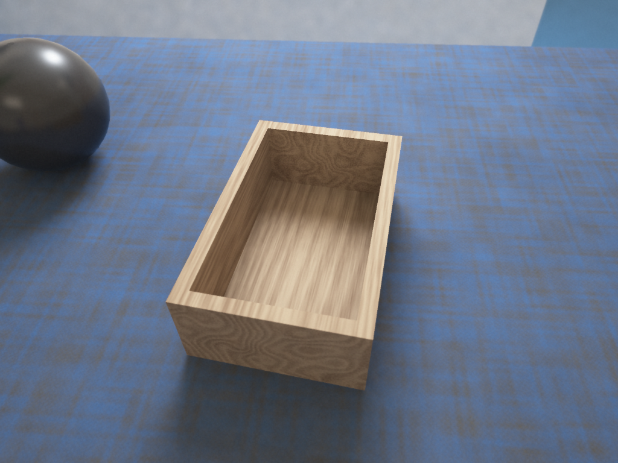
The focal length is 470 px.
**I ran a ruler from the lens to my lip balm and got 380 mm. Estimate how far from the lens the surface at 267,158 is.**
233 mm.

